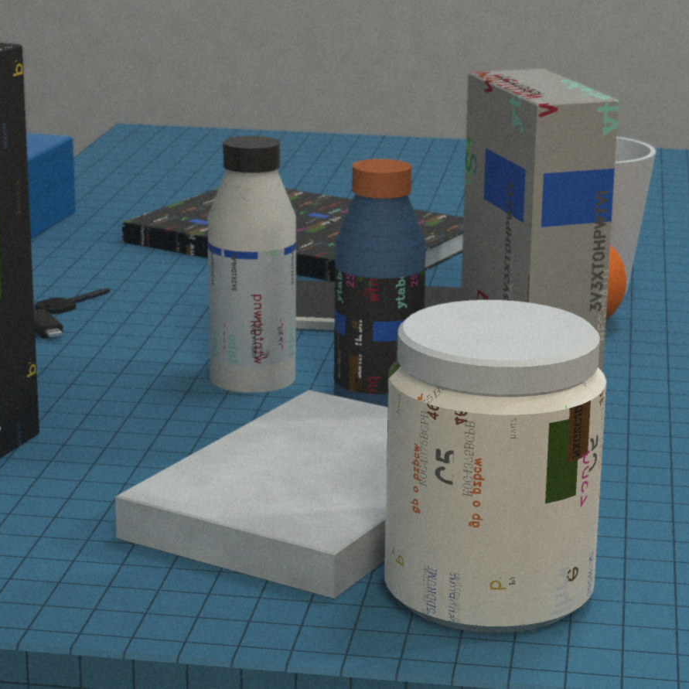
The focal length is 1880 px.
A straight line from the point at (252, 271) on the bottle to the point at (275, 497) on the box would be 195 millimeters long.
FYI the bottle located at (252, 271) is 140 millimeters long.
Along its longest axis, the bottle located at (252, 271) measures 140 millimeters.
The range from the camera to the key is 1174 millimeters.
